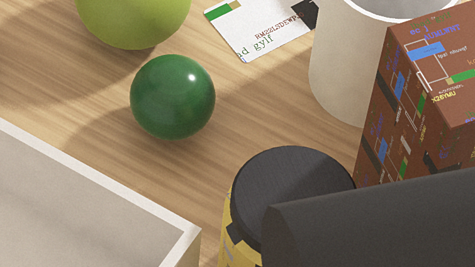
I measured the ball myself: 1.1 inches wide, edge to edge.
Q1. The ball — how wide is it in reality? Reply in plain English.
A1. Edge to edge, the ball spans 1.1 inches.

